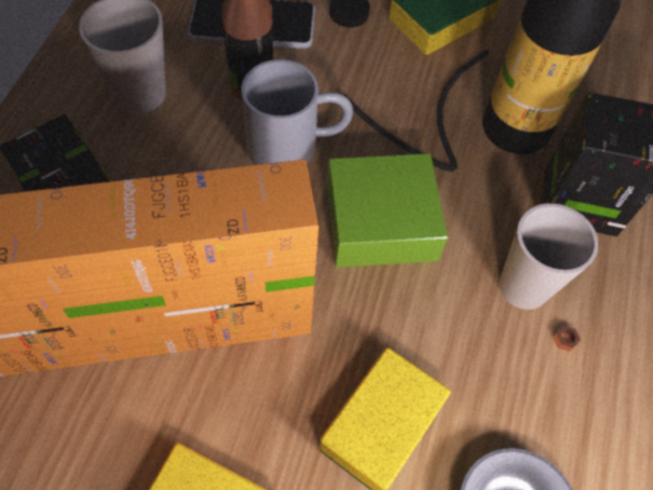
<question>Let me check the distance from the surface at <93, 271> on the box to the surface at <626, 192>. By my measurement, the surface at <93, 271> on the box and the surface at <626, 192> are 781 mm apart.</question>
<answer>Straight-line distance, the surface at <93, 271> on the box to the surface at <626, 192>: 781 mm.</answer>
